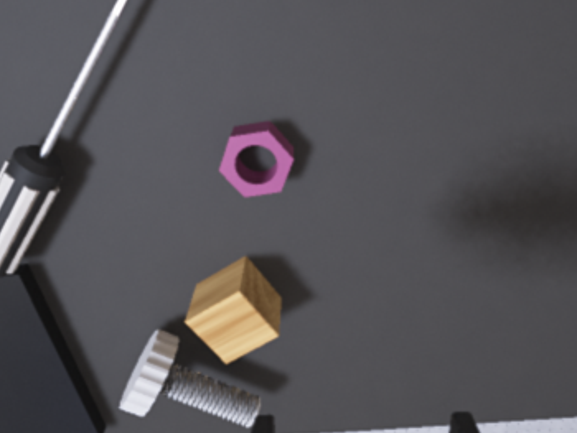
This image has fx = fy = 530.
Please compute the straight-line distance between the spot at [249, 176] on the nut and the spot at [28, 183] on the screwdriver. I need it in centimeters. 8.3 cm
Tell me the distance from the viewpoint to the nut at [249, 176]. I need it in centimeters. 21.8 cm
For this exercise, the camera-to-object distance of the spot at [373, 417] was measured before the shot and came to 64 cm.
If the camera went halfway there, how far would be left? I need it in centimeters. 32 cm
